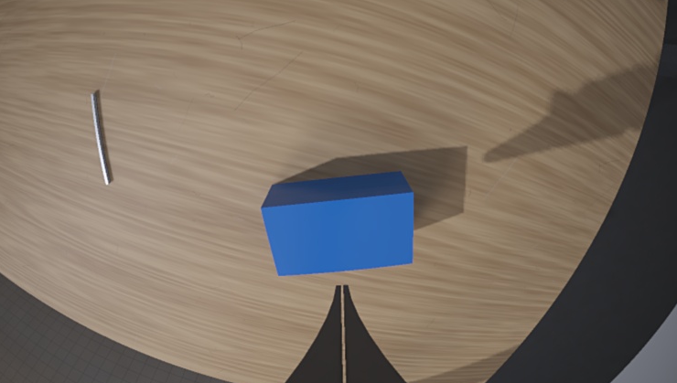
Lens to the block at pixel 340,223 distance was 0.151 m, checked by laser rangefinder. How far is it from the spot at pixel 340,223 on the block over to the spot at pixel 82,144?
I get 0.19 m.
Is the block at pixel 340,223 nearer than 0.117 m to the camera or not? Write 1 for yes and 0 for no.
0
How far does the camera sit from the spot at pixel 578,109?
The depth is 0.155 m.
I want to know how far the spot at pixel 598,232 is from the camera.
The depth is 1.126 m.
